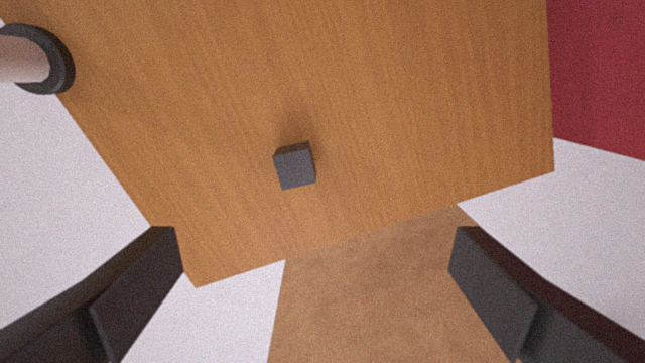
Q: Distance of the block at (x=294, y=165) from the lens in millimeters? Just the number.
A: 383
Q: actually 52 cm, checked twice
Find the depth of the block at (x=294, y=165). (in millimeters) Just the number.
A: 520
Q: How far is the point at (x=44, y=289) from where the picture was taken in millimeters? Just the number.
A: 1975
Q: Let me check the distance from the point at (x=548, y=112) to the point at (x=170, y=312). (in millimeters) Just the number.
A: 2547
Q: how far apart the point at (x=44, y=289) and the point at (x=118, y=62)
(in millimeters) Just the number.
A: 2464
